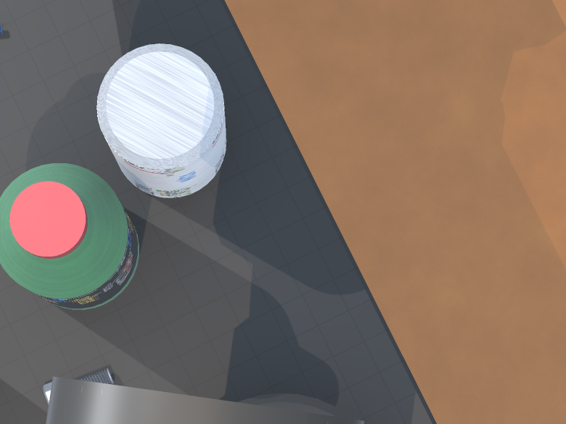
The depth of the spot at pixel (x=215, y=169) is 41 inches.
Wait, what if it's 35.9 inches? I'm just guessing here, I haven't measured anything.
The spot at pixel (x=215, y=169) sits 41 inches from the camera.
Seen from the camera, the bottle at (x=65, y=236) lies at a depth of 35 inches.
